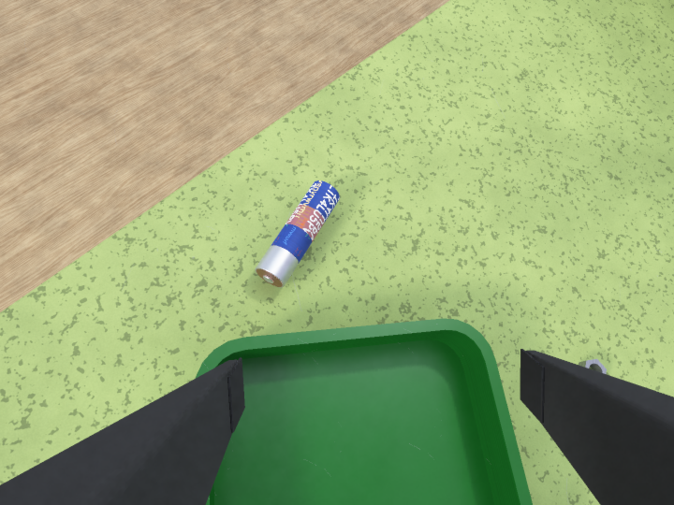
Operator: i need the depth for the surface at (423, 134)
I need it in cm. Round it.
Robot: 31 cm.
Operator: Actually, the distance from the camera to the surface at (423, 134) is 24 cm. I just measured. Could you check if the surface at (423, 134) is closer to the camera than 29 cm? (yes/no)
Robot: Yes.
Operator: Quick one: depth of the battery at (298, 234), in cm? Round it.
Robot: 19 cm.
